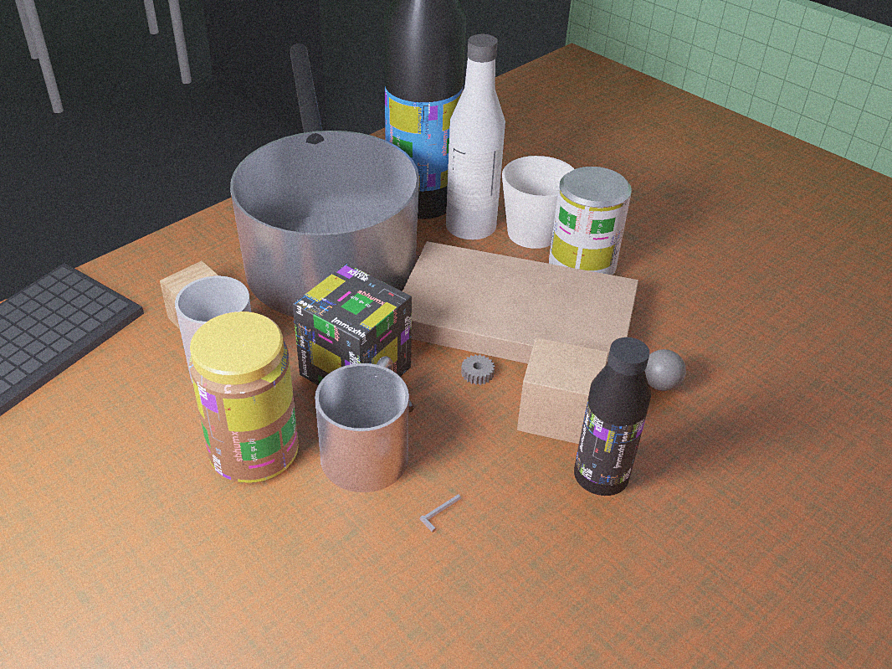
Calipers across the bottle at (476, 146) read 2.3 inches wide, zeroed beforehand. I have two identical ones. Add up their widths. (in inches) Going by the figure you gave, it's 4.6 inches.
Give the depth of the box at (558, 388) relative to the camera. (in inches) That's 32.4 inches.
